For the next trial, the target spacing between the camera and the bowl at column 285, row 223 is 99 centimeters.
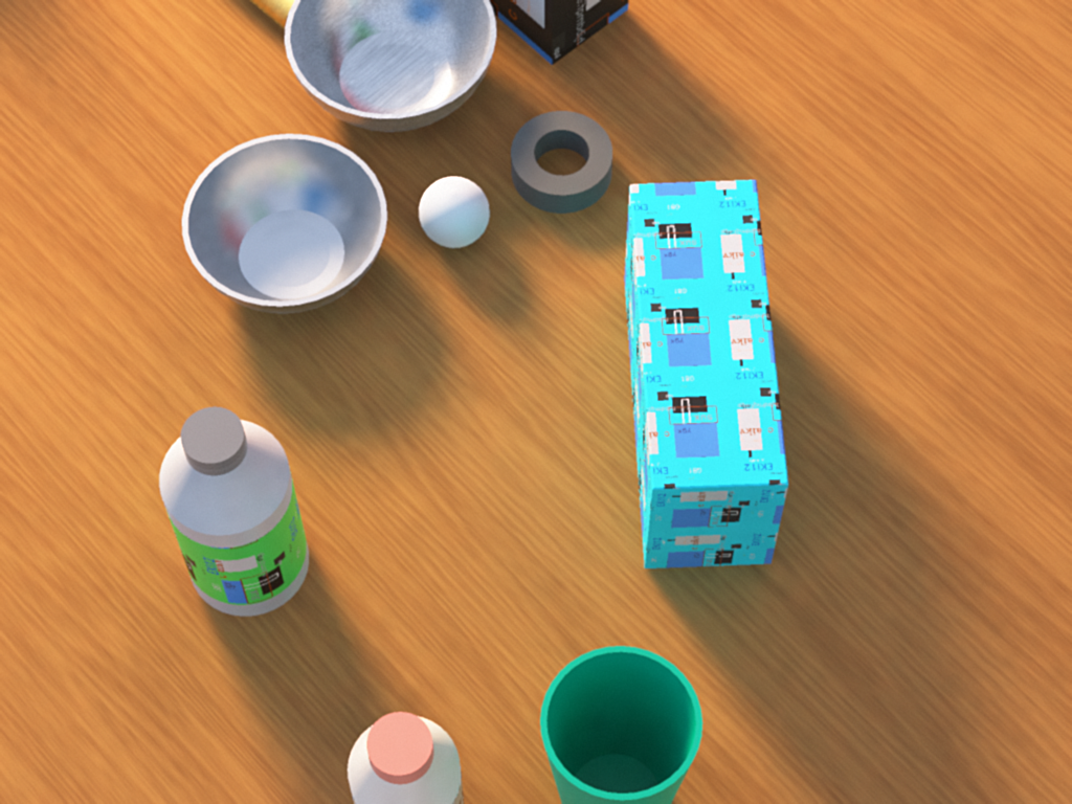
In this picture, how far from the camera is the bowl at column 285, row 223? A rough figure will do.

125 centimeters

